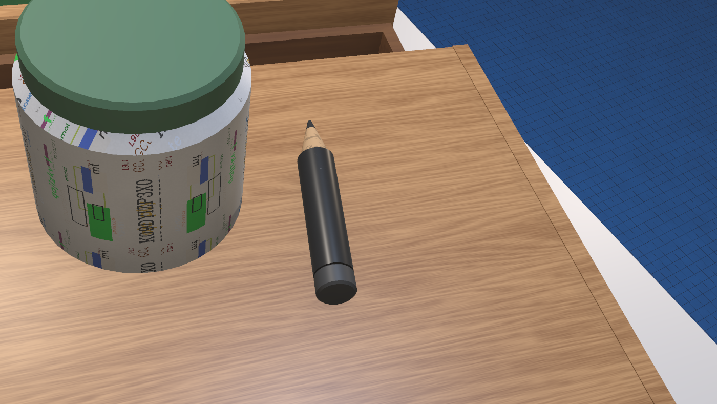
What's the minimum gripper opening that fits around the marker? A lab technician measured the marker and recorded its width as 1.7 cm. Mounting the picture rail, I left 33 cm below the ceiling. 1.7 cm
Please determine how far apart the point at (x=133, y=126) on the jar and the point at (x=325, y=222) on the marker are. It comes to 10.6 cm.
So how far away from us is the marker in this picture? 38.1 cm.
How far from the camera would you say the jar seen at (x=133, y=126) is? Depth: 30.3 cm.
